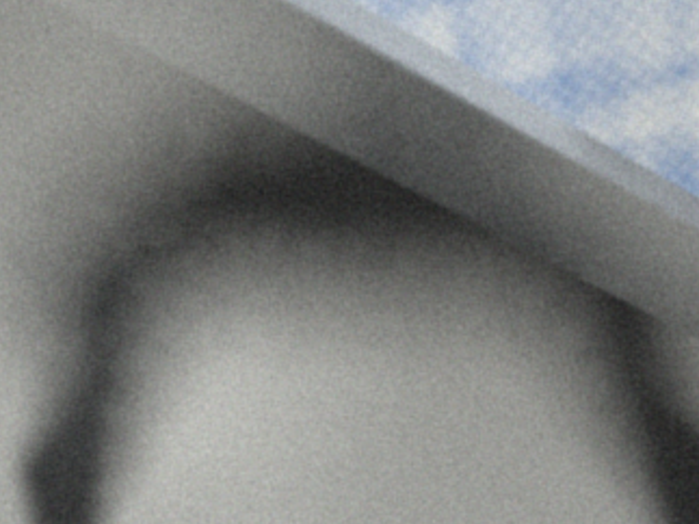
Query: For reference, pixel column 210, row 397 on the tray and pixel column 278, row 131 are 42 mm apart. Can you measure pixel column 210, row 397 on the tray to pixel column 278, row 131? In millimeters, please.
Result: 42 mm
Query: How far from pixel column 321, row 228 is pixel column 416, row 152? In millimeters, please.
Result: 34 mm
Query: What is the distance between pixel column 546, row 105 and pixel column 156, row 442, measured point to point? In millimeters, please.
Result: 75 mm
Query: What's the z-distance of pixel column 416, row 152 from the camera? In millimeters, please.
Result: 82 mm
